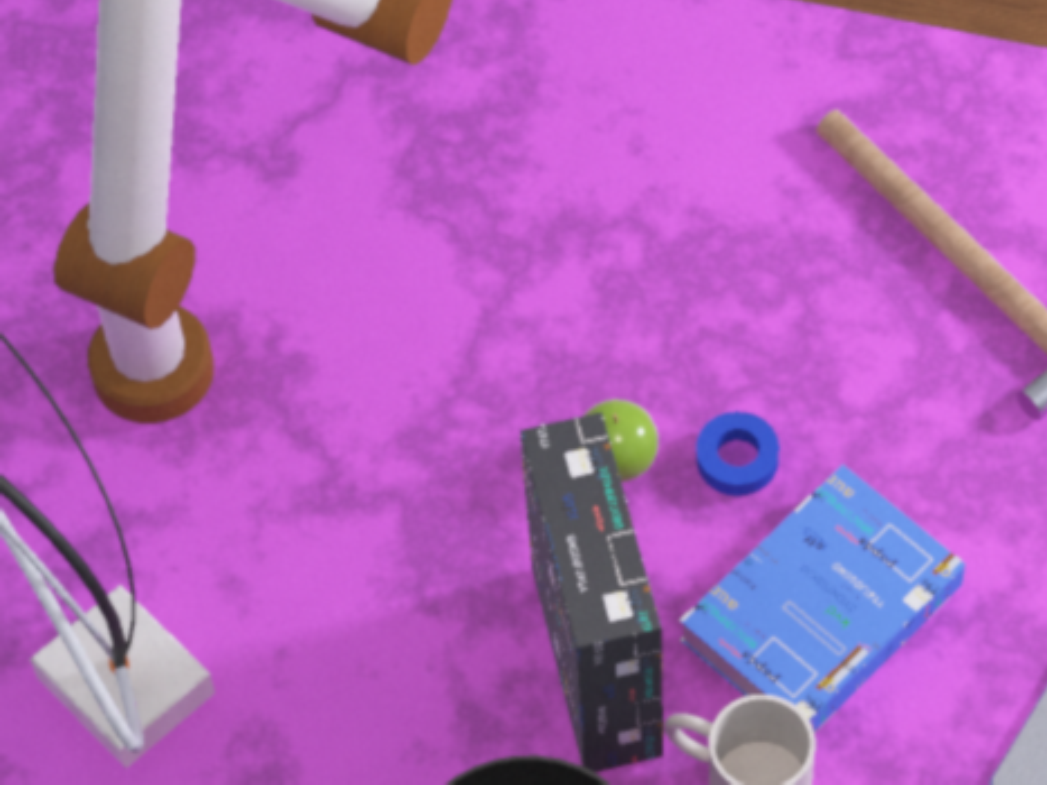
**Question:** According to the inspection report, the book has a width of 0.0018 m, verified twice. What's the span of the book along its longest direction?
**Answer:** 0.18 m

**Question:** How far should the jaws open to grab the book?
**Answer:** 0.0018 m can't be right. It looks like about 0.12 m.

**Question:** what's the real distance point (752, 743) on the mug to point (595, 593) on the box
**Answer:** 0.23 m

